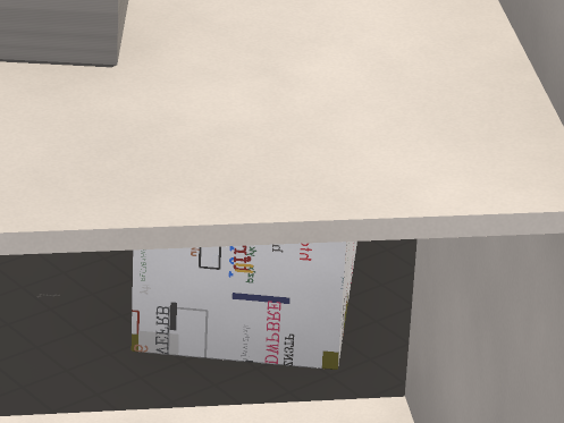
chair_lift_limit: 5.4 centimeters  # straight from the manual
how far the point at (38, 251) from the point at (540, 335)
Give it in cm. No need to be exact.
13
